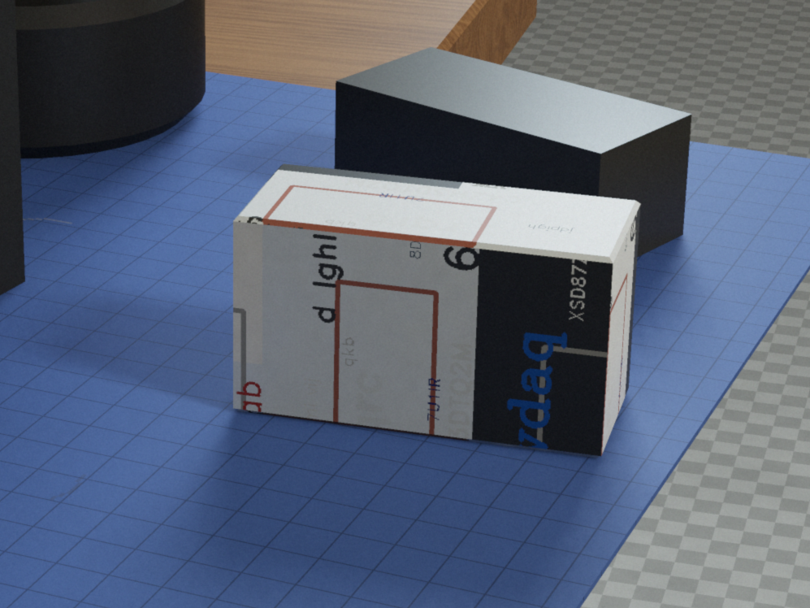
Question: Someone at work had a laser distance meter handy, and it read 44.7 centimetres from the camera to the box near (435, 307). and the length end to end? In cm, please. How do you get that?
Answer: Distance from the camera: about 44.7 cm, as given
Opposite edges: (233, 289), (631, 330)
Size in pixels = sqrt((631 - 233)^2 + (330 - 289)^2) = 400 px
Focal length: about 2580 px
Real size = distance from the camera * size in pixels / focal length = 44.7 * 400 / 2580 = 6.9 cm
